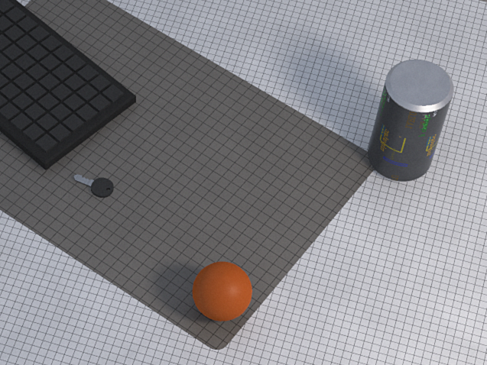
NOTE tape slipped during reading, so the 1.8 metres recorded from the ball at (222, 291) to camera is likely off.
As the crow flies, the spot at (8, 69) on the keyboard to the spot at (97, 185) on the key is 0.17 metres.
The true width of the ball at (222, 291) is 0.06 metres.
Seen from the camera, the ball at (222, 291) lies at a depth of 1.38 metres.
